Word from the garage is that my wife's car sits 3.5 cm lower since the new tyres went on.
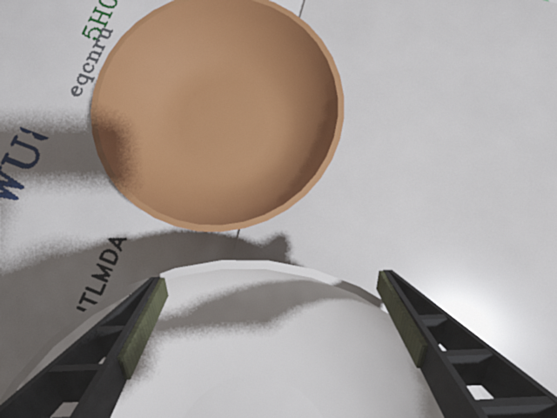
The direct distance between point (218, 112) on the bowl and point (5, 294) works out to 14.9 cm.
